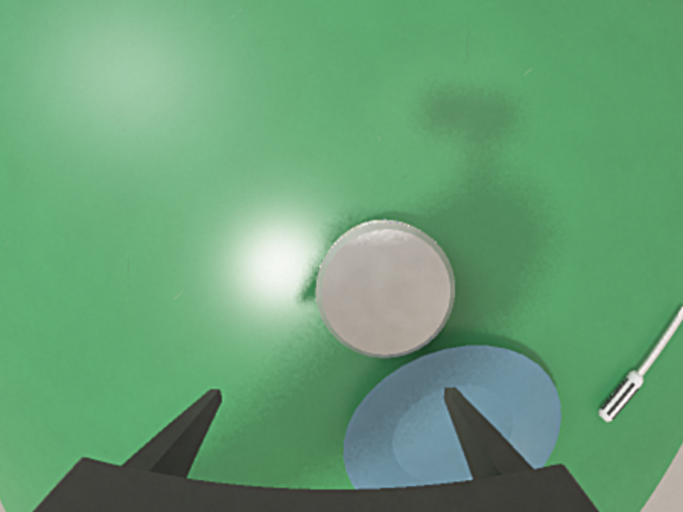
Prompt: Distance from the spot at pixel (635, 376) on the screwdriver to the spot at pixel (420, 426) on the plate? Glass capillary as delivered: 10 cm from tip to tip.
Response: 19.8 cm

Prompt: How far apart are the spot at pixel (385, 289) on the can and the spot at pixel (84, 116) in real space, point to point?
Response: 27.9 cm

